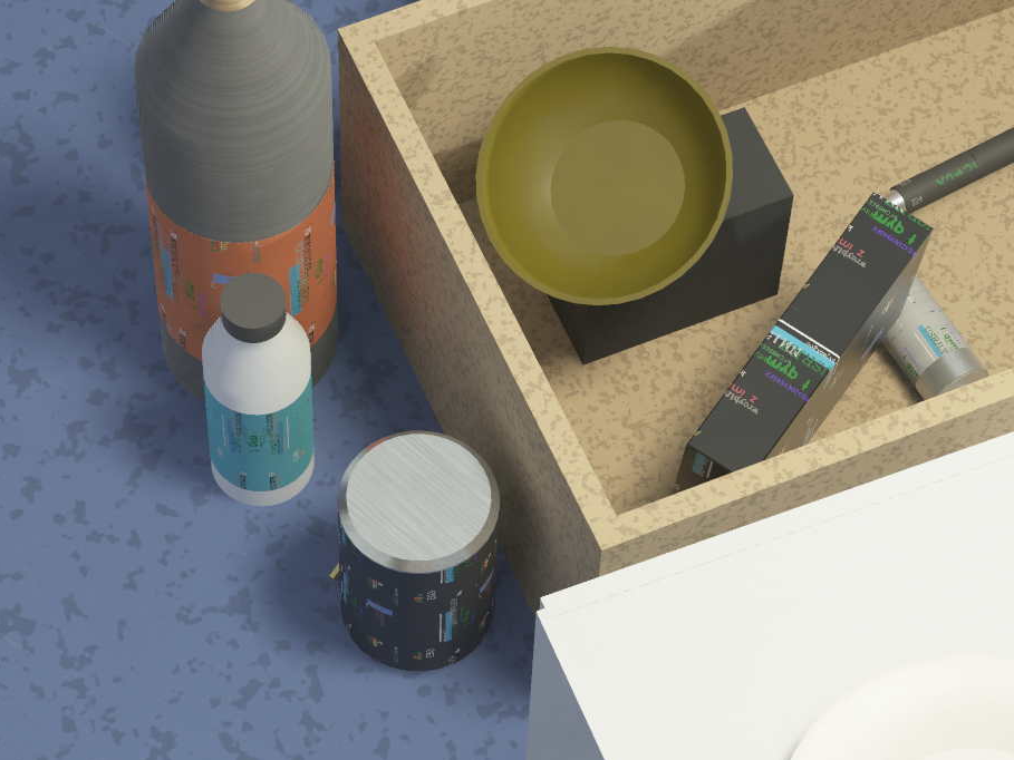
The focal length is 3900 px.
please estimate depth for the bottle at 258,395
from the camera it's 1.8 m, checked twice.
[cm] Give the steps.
Depth = 180.0 cm, as given
No estimate is needed, so the answer is 180.0 cm.
